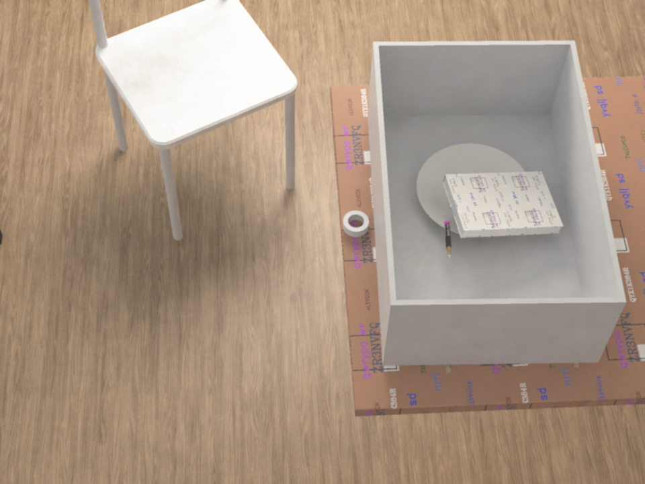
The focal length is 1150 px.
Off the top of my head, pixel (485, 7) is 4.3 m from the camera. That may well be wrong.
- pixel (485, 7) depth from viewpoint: 3.9 m
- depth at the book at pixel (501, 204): 2.2 m
